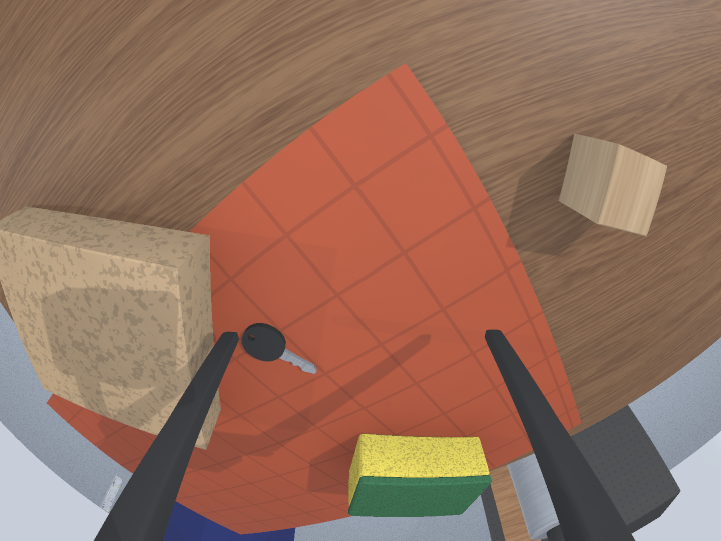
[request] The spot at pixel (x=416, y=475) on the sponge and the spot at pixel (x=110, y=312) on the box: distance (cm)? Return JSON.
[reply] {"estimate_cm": 19.3}
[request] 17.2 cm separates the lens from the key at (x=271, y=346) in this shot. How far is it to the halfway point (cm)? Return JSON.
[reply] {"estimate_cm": 8.6}
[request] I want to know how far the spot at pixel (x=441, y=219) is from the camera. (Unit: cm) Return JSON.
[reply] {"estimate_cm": 14.5}
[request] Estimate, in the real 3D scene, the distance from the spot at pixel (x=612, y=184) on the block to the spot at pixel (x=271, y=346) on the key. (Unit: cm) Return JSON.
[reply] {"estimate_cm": 17.6}
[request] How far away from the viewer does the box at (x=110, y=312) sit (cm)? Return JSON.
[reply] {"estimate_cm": 12.5}
